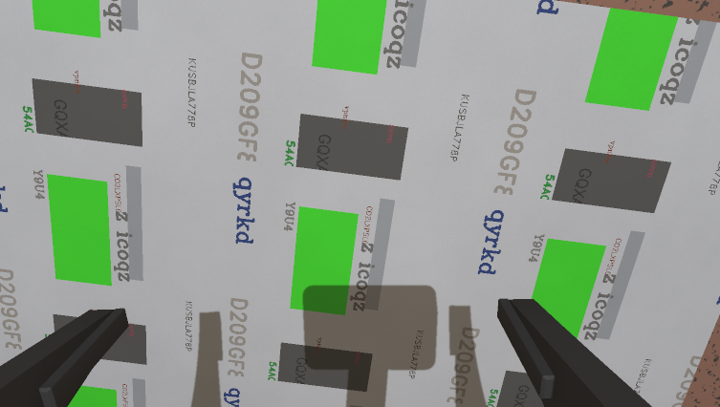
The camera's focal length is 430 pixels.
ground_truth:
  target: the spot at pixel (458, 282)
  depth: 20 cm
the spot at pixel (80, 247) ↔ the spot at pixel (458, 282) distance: 17.6 cm
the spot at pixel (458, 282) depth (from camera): 20 cm
